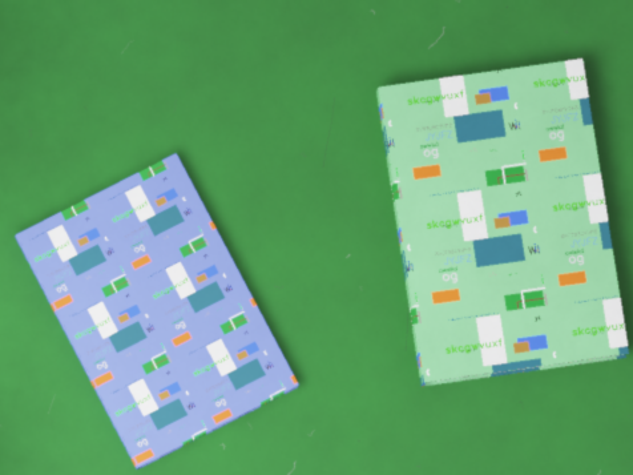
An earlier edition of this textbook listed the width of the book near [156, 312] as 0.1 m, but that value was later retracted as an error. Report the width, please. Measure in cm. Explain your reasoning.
Depth ≈ 320.7 cm
Edge pixels: (76, 353), (237, 269)
Size in the image = √((237 − 76)² + (353 − 269)²) = 182 px
Focal length ≈ 4730 px
Real size = depth × size in the image ÷ focal length = 320.7 × 182 ÷ 4730 = 12.3 cm
